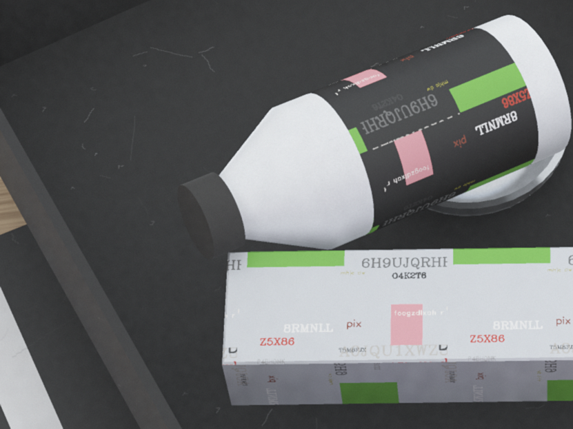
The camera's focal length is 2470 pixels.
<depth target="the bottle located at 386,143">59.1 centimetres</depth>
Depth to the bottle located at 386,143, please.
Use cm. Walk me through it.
Distance from the camera ≈ 59.1 cm (as stated)
So the depth is 59.1 cm.
